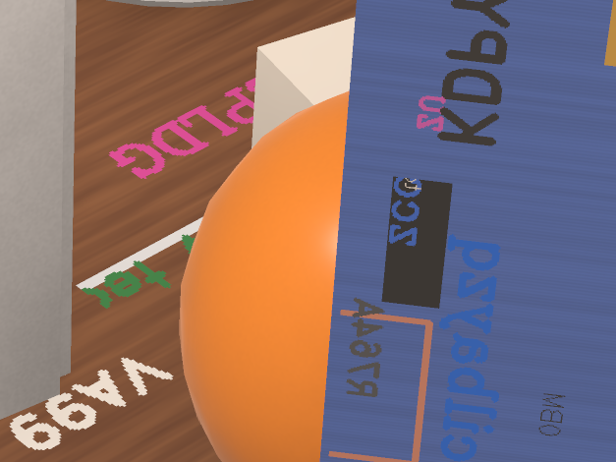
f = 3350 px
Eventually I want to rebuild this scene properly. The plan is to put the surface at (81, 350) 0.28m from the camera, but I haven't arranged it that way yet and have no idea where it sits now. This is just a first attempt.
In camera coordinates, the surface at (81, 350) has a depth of 0.549m.
